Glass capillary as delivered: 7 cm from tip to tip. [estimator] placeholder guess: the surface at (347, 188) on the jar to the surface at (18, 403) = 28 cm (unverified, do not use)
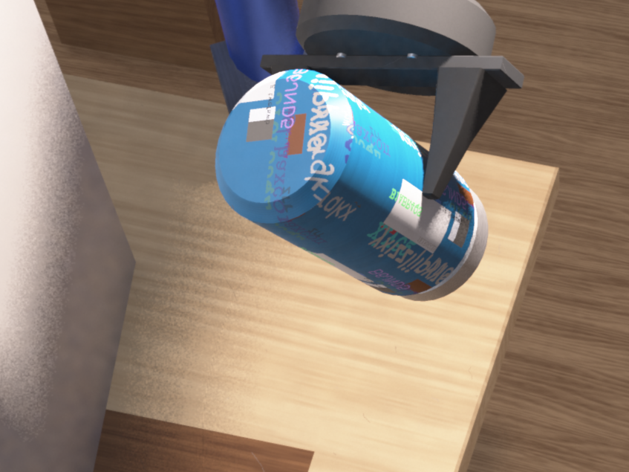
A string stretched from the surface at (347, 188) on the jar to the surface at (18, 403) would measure 35 cm.
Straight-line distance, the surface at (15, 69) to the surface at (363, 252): 32 cm.
